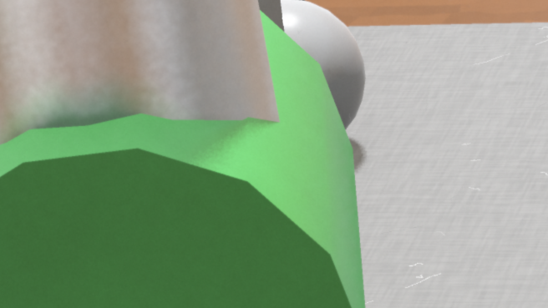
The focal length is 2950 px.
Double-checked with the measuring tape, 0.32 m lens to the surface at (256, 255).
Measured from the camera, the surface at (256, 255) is 0.32 m away.
